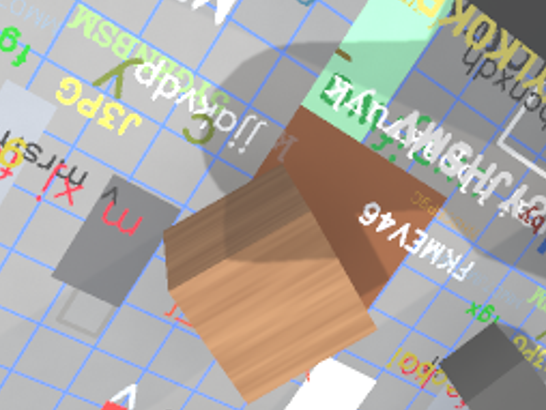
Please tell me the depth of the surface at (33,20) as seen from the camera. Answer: About 26.1 cm.
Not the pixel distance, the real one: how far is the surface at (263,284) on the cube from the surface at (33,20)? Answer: The distance is about 11.7 cm.
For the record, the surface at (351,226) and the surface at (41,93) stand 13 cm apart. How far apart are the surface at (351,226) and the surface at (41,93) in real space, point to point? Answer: You said it's 13 cm.
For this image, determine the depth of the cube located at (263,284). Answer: That's 25.8 cm.
